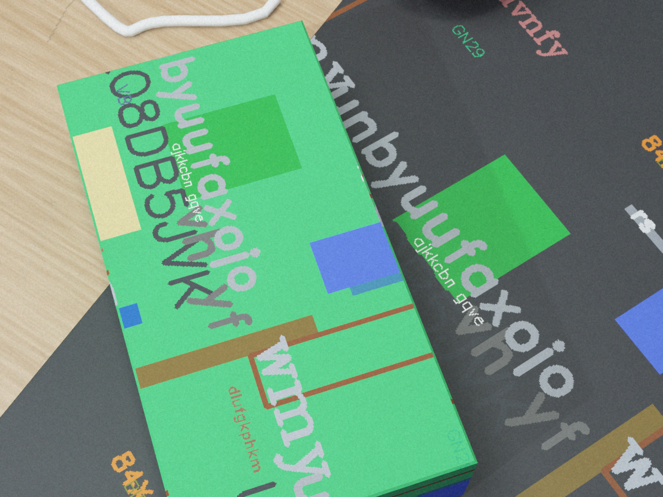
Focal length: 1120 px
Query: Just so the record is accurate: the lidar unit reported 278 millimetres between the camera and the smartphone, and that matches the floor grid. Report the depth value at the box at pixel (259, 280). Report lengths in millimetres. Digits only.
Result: 354
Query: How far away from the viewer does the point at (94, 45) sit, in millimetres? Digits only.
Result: 443
